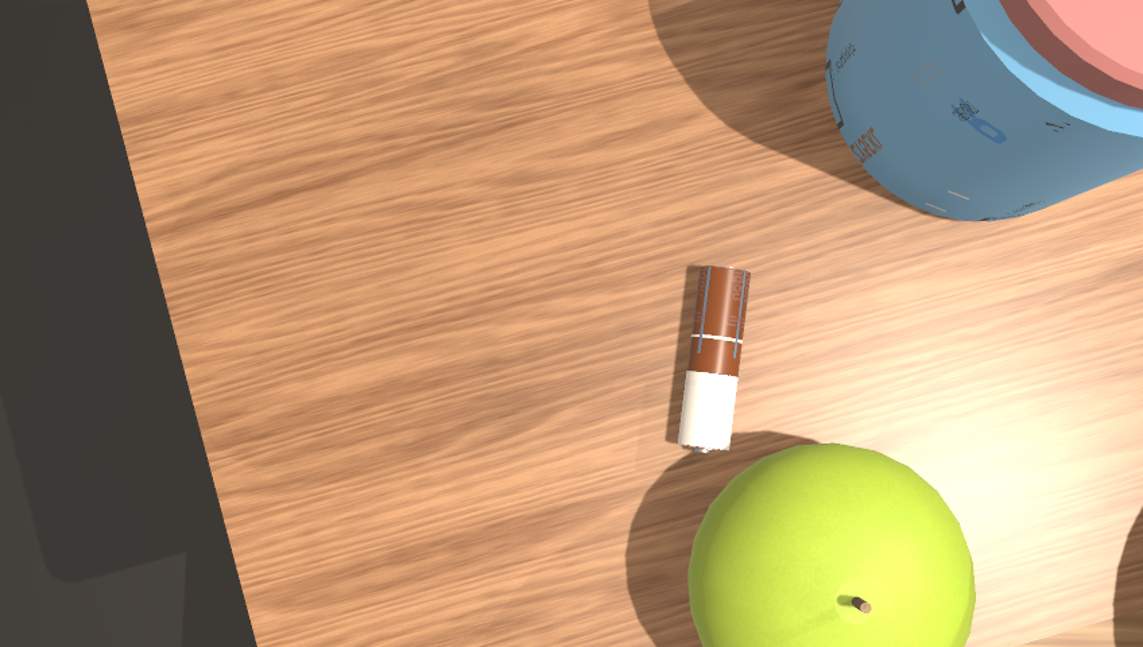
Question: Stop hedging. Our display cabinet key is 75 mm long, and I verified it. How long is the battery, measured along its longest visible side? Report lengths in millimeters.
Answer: 51

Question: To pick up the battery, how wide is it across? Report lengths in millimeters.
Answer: 14

